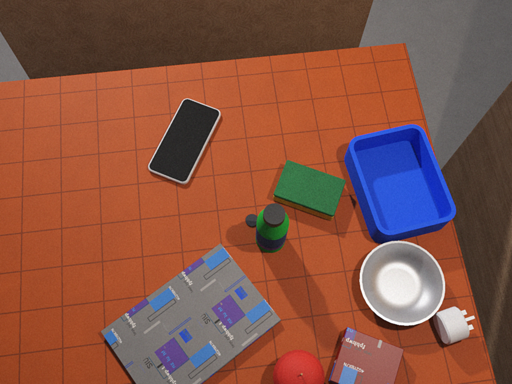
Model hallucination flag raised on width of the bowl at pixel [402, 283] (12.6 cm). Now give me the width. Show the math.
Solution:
Depth ≈ 83.9 cm
Edges: (371, 251), (433, 314)
Span in the image = √((433 − 371)² + (314 − 251)²) = 88 px
Focal length ≈ 580 px
Physical span = depth × span in the image / focal length = 83.9 × 88 / 580 = 12.7 cm
